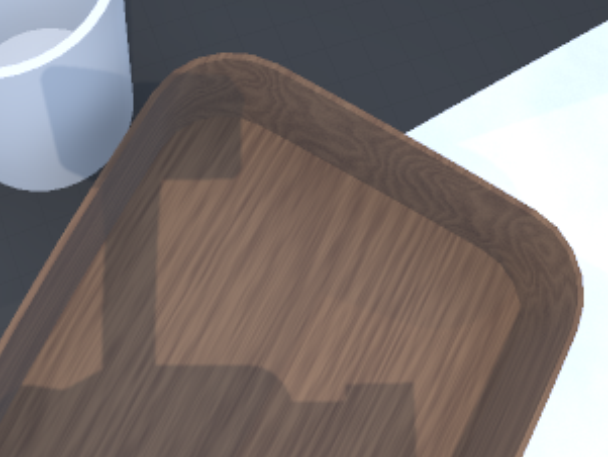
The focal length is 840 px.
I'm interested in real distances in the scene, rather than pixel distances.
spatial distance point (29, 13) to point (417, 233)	17 cm
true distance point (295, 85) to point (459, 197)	7 cm
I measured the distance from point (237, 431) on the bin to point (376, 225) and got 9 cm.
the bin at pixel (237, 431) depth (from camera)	28 cm
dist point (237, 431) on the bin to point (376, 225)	9 cm
